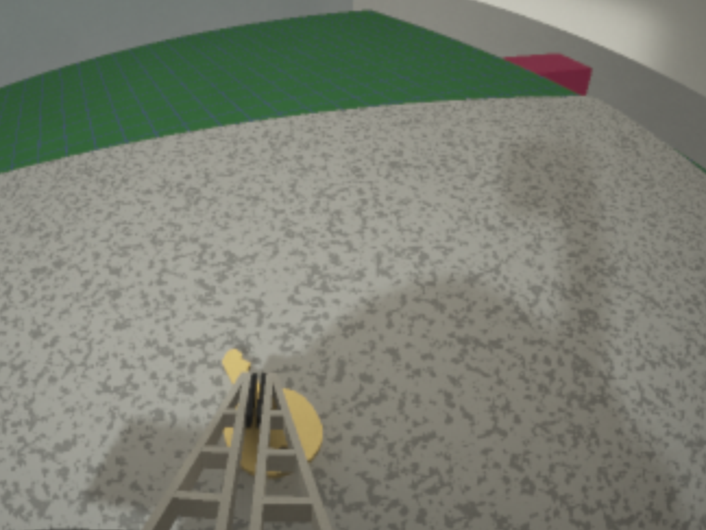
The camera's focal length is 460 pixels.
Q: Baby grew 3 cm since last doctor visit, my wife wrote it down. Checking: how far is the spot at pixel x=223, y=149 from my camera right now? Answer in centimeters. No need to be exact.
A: ~24 cm
